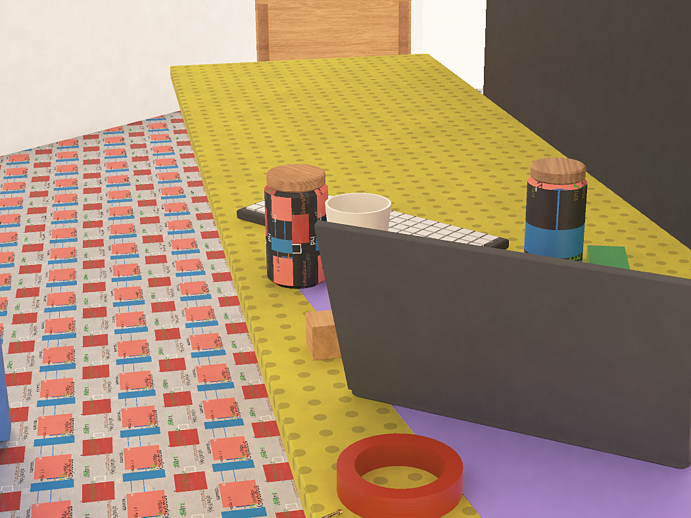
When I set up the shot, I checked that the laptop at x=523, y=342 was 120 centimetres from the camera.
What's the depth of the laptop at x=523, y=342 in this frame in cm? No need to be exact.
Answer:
120
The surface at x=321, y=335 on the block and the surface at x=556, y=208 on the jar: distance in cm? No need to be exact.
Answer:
37
